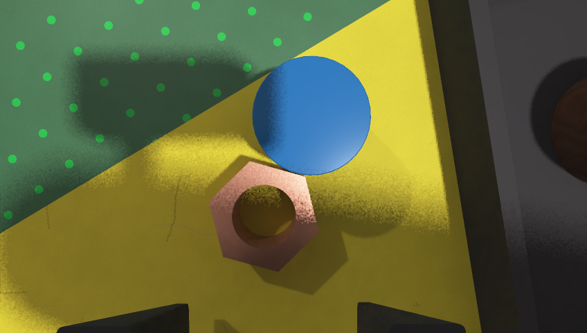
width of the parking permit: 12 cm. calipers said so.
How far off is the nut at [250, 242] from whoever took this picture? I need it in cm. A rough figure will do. About 13 cm
